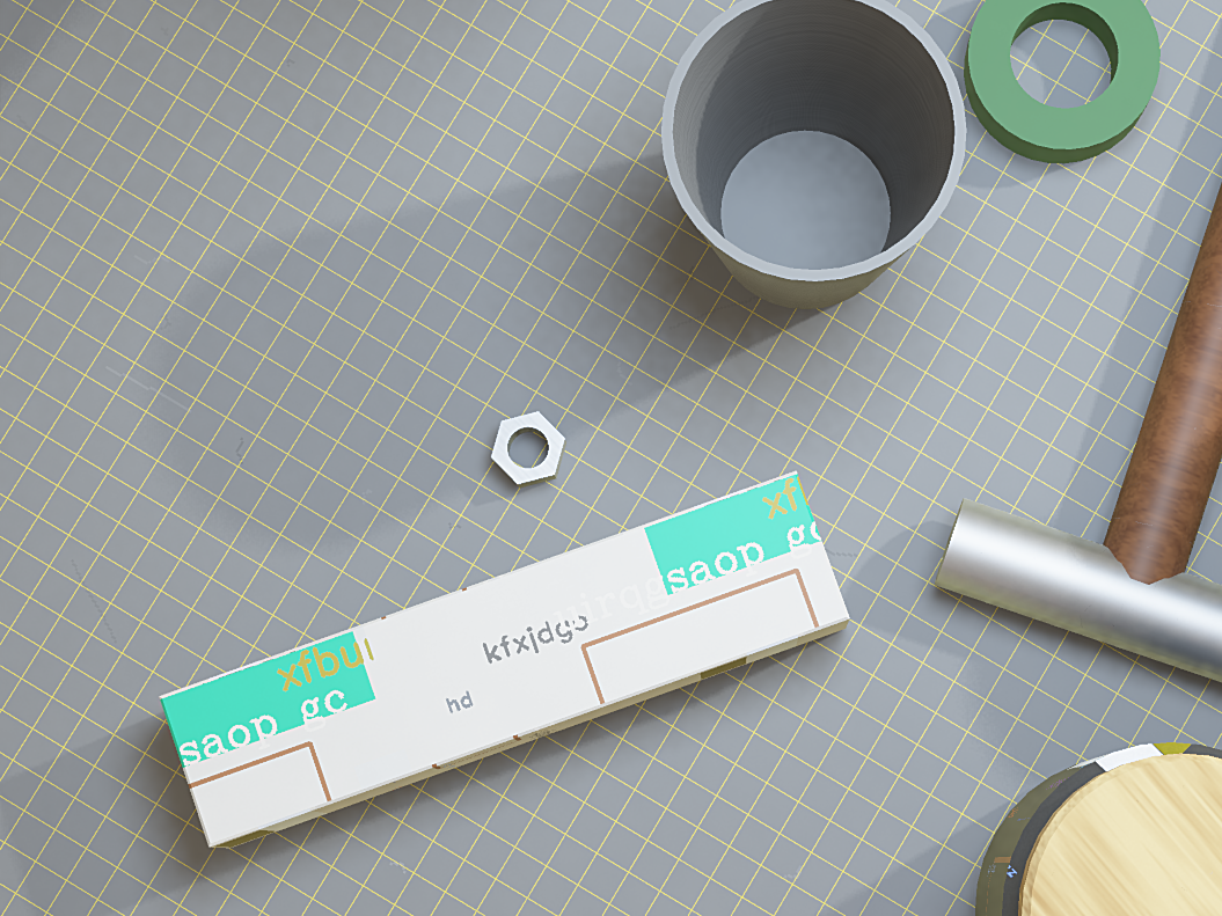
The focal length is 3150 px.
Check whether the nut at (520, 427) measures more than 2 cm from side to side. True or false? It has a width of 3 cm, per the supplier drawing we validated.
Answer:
True
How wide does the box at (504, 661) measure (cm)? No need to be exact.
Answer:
~6 cm
